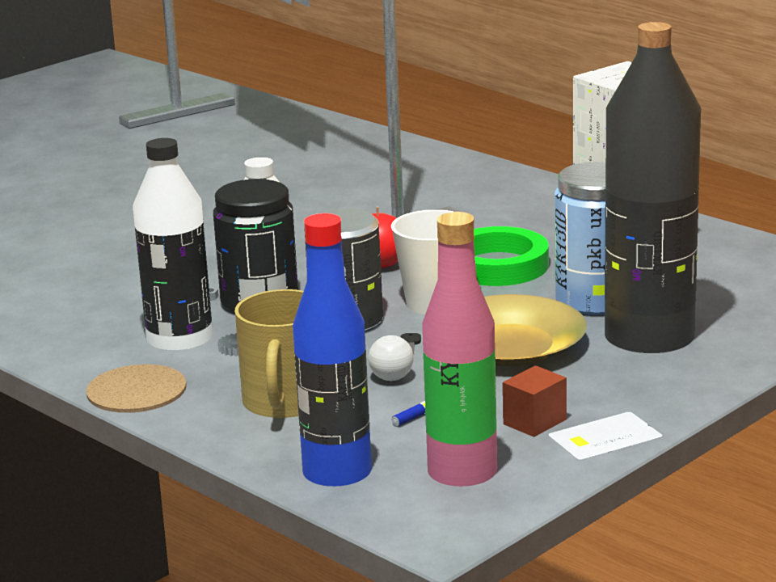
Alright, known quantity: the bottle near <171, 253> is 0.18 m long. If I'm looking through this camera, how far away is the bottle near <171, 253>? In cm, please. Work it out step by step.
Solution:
Actual span = 18.0 cm (as stated)
Opposite edges: (160, 138), (181, 349)
Span in pixels = √((181 - 160)² + (349 - 138)²) = 212 px
Focal length ≈ 1870 px
Depth = focal length · actual span / span in pixels = 1870 · 18.0 / 212 = 158.8 cm
